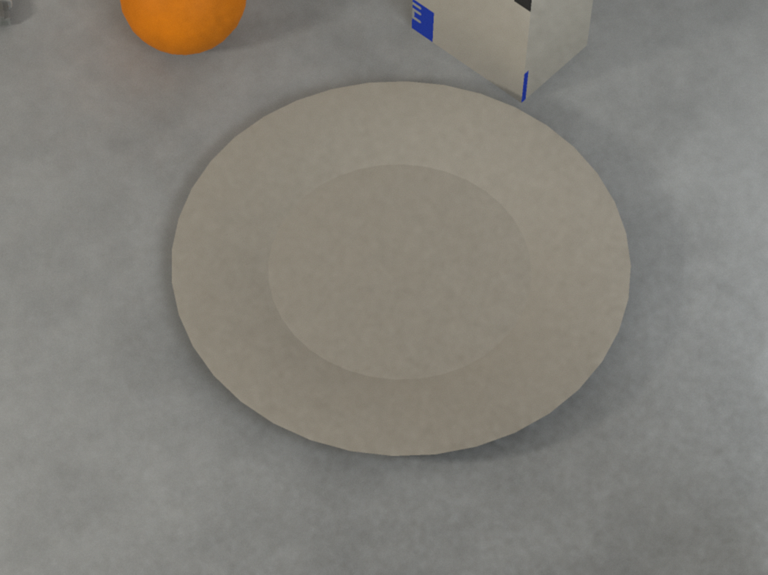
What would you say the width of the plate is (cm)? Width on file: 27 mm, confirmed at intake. It looks closer to 27 centimeters, so I'd double-check that 27 mm.
